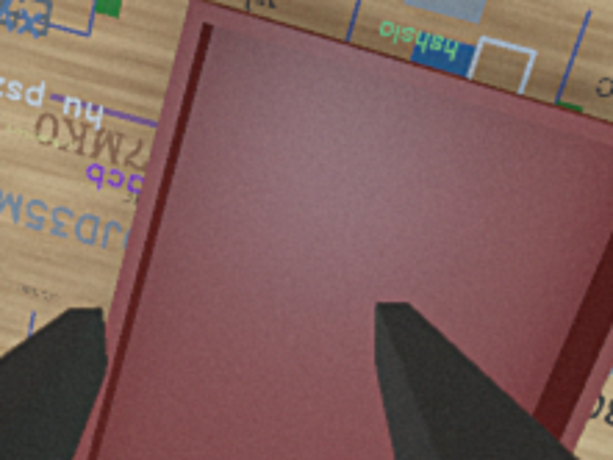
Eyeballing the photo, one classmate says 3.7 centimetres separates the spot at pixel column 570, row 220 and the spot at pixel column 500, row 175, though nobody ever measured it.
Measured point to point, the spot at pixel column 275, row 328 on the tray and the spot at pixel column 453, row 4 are 15.6 centimetres apart.
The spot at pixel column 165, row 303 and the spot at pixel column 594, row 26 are 21.2 centimetres apart.
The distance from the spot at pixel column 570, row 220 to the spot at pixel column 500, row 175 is 3.4 centimetres.
